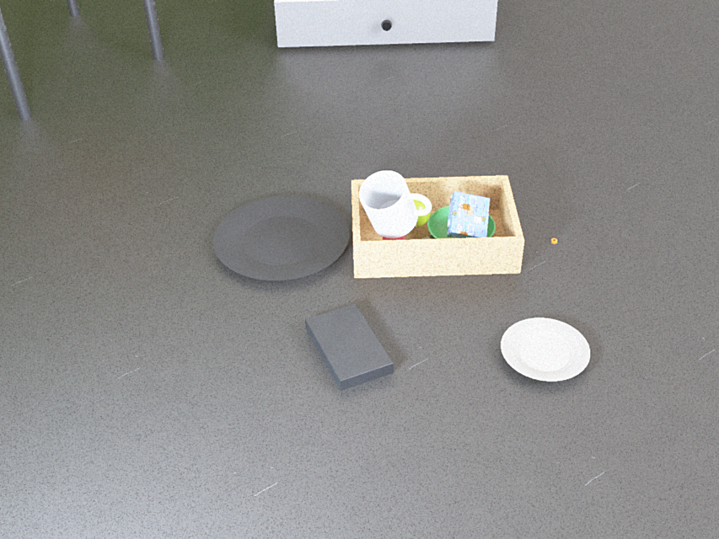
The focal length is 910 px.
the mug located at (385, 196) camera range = 1.67 m.
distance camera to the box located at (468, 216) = 1.66 m.
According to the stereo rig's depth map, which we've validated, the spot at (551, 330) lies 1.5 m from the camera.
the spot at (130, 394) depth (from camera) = 1.42 m.
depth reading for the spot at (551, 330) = 1.5 m.
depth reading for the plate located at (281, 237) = 1.71 m.
